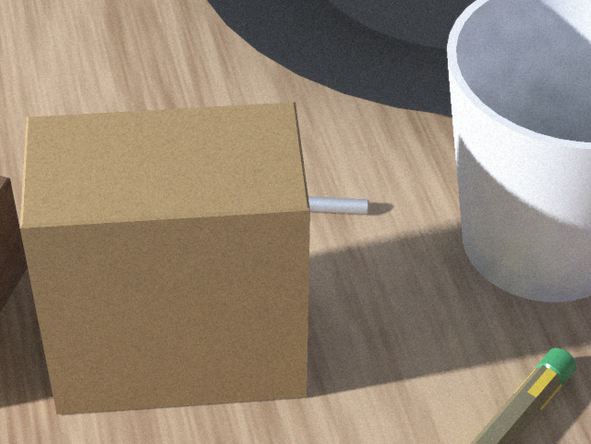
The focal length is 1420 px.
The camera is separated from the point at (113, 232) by 40.9 cm.
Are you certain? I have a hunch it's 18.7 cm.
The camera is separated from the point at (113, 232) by 40.9 cm.
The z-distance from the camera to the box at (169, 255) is 41.8 cm.
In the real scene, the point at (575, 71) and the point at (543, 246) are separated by 7.2 cm, point to point.
